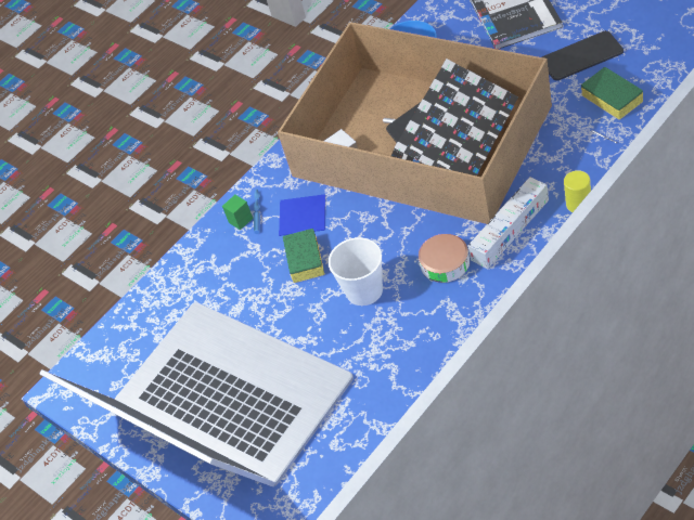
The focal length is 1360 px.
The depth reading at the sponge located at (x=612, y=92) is 8.1 feet.
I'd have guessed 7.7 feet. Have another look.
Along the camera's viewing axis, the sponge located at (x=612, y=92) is 8.1 feet out.
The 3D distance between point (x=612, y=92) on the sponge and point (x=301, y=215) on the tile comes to 2 feet.
